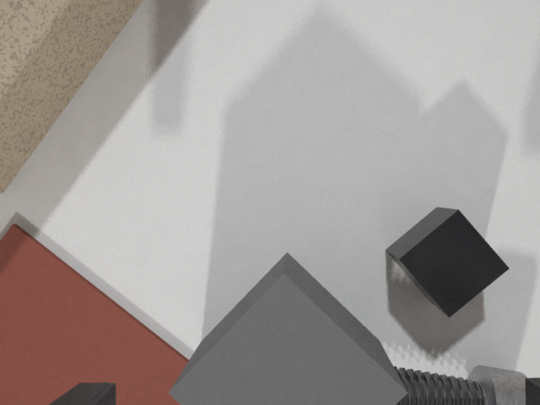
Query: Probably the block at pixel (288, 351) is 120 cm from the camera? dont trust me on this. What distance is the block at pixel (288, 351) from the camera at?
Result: 12 cm.
